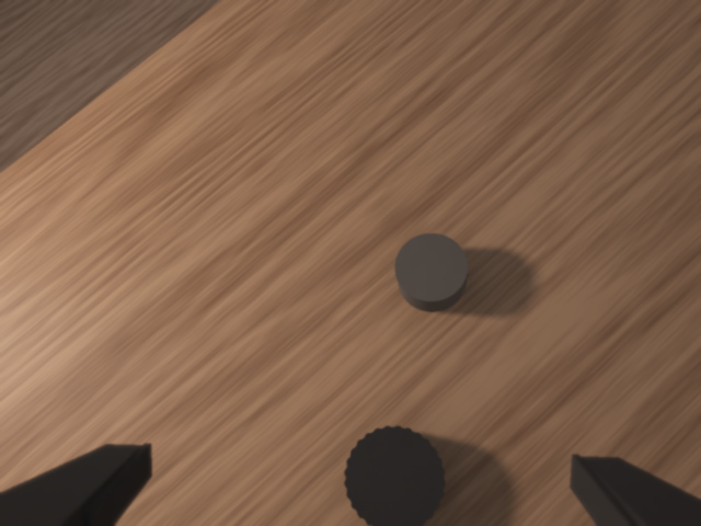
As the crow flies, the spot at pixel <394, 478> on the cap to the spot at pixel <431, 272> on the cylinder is 9.7 centimetres.
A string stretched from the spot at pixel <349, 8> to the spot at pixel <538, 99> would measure 13.6 centimetres.
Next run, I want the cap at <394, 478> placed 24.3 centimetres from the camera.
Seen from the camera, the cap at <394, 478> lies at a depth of 25.9 centimetres.
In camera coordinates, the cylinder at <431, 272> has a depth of 28.7 centimetres.
